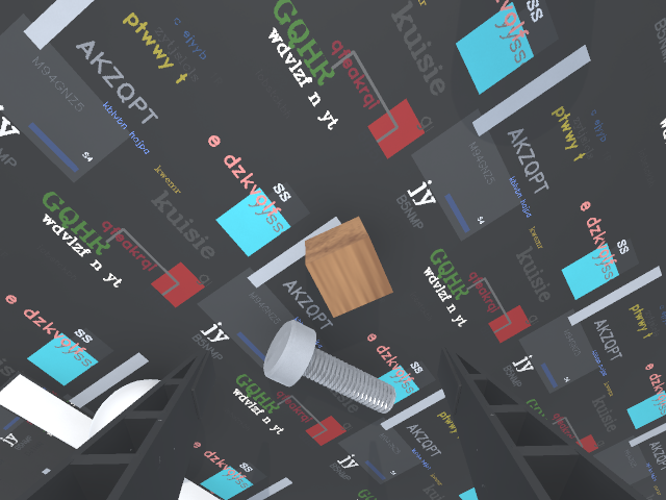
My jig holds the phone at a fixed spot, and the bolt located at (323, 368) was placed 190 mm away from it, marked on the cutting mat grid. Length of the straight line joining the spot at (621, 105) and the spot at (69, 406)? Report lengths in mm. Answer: 341
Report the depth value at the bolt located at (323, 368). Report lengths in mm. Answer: 190
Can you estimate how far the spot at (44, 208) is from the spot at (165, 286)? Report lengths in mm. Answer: 65
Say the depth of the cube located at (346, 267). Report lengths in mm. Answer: 158
